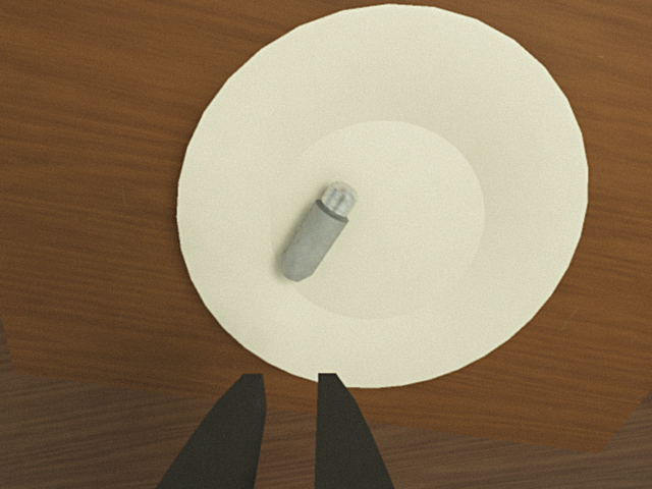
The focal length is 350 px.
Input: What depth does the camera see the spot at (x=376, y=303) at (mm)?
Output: Around 205 mm.
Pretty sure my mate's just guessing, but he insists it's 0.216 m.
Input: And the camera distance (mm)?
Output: I'd estimate 205 mm.
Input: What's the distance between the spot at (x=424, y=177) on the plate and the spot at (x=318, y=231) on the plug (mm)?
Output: I'd say 60 mm.
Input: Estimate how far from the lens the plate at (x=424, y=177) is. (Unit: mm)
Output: About 173 mm from the camera.
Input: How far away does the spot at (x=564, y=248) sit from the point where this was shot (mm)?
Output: It's about 177 mm away.
